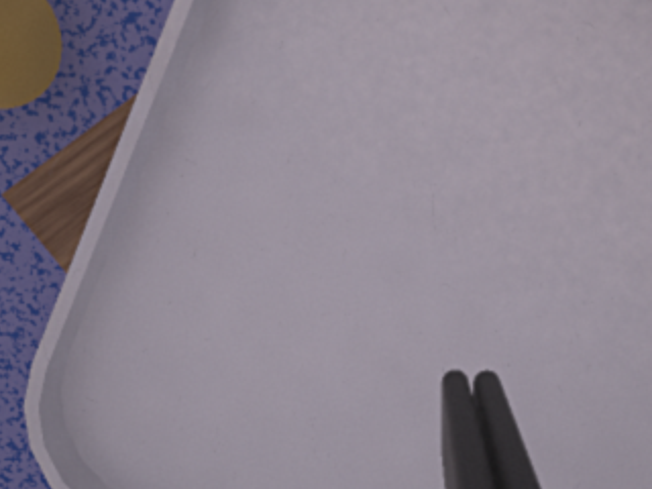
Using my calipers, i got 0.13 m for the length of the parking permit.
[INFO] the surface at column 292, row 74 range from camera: 0.133 m
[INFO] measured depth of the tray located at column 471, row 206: 0.133 m
